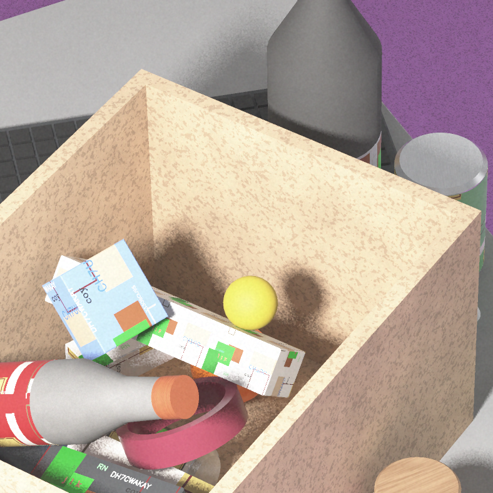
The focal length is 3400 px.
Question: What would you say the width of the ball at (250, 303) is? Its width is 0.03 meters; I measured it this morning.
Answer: For the ball at (250, 303), the width is 0.03 meters.

